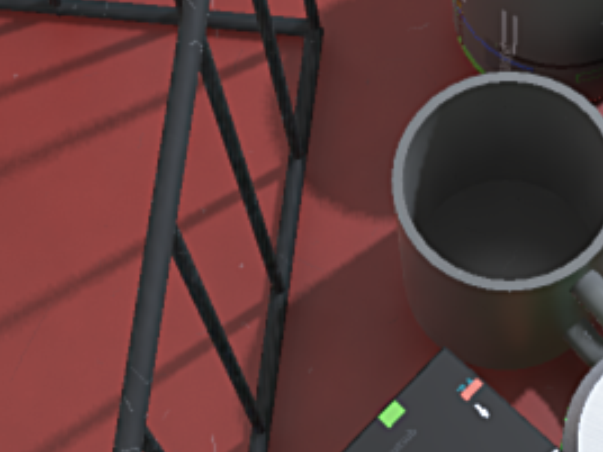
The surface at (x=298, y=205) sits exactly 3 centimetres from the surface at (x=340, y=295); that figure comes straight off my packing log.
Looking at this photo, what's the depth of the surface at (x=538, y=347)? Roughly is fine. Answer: 56 centimetres.
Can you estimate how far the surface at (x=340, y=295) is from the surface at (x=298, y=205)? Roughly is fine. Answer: 3 centimetres.
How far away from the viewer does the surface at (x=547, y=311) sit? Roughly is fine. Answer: 53 centimetres.
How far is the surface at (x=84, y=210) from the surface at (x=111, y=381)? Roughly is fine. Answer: 5 centimetres.
